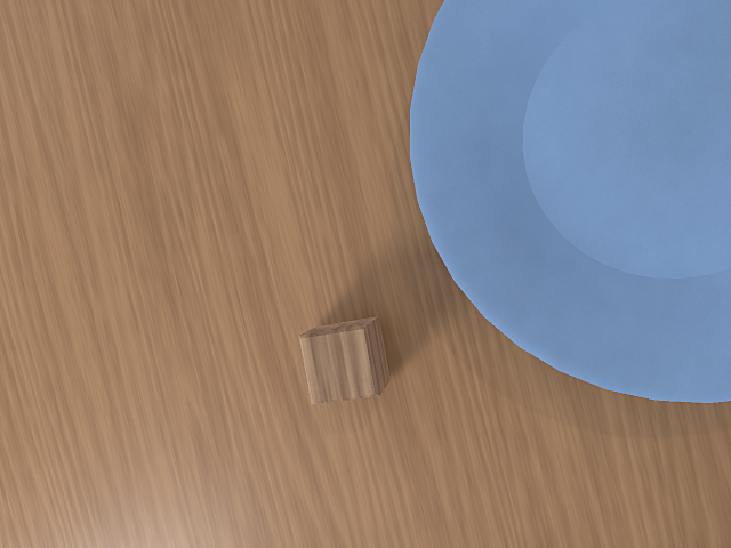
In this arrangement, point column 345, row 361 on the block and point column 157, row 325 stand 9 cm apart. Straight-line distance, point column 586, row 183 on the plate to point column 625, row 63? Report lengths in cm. about 4.1 centimeters
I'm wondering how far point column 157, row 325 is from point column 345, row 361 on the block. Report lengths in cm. 9 centimeters
